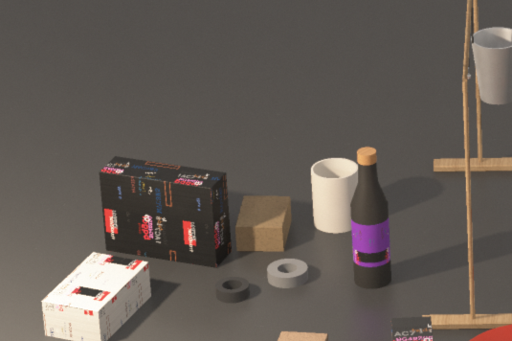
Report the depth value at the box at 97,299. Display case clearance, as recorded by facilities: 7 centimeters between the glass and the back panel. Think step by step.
True span ≈ 12.0 cm
Opposite edges: (70, 272), (122, 324)
Apparent span = √((122 − 70)² + (324 − 272)²) = 74 px
Focal length ≈ 3540 px
Depth = focal length × true span ÷ apparent span = 3540 × 12.0 ÷ 74 = 574.1 cm
